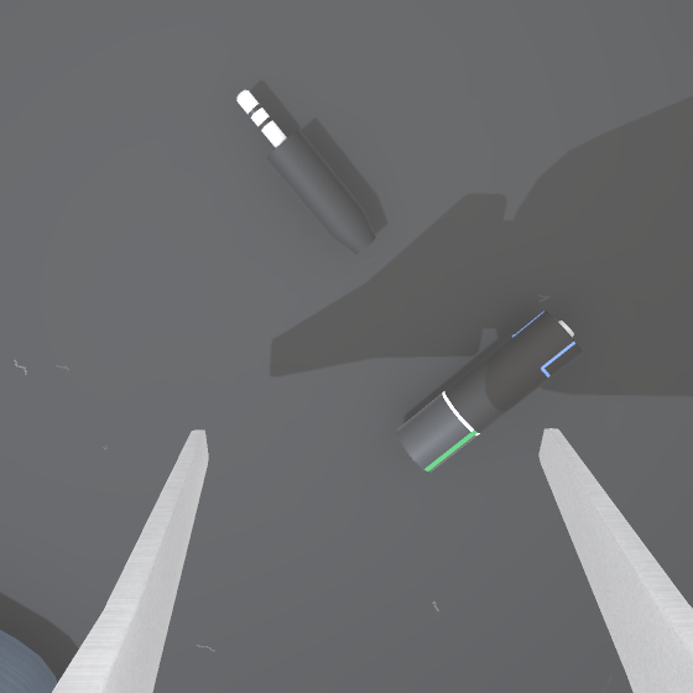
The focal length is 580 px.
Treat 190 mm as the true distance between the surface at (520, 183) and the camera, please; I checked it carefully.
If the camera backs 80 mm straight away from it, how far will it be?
270 mm
